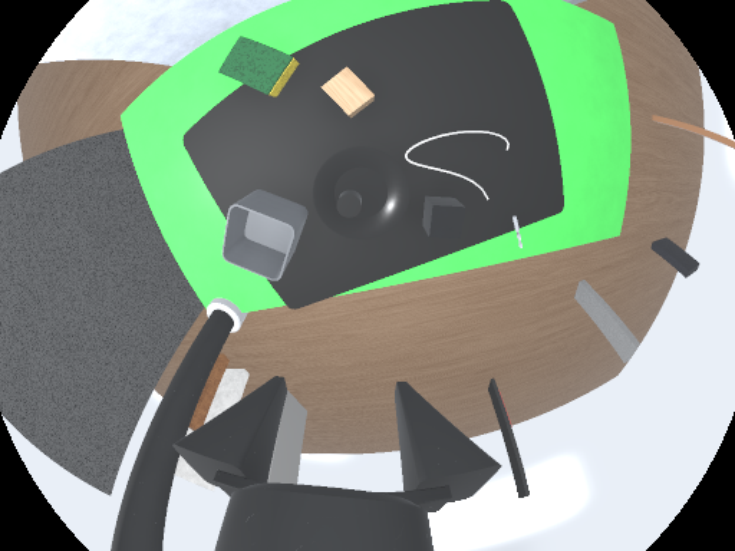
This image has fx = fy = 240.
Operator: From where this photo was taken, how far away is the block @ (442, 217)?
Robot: 32 cm.
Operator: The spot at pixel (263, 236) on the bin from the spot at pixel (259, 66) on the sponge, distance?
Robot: 27 cm.
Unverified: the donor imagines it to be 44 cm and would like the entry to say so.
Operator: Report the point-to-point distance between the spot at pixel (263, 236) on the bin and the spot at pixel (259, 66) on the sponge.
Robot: 27 cm.
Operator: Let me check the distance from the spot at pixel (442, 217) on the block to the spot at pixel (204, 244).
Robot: 43 cm.
